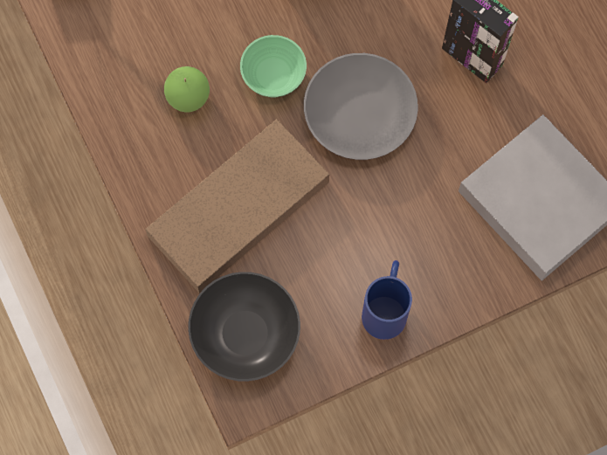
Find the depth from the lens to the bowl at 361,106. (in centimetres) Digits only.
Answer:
243
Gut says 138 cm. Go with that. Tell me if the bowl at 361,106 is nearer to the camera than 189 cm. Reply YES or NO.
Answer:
NO
